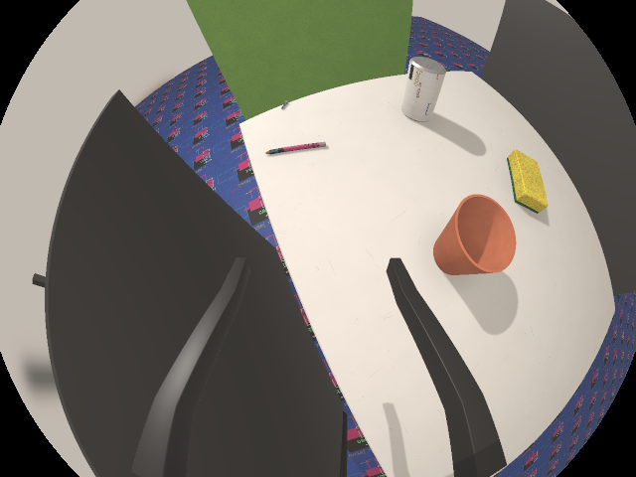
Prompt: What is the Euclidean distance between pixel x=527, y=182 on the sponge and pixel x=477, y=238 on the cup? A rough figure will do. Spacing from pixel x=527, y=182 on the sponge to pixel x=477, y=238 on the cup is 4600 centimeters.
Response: 4600 centimeters can't be right. It looks like about 19 centimeters.

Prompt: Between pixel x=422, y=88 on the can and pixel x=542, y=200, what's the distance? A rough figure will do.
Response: 30 centimeters

